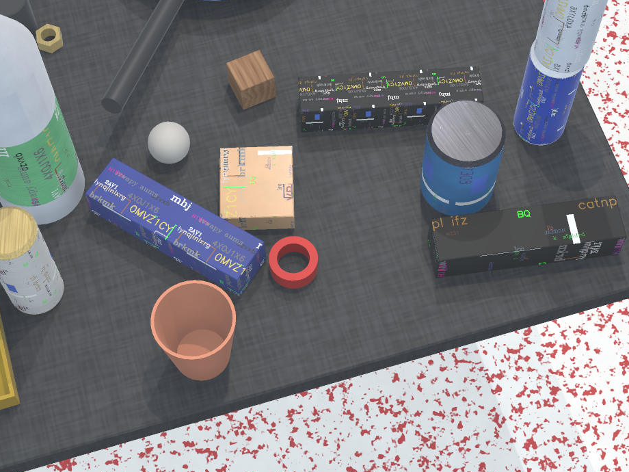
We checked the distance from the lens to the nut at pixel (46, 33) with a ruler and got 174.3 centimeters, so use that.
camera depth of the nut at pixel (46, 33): 174.3 centimeters
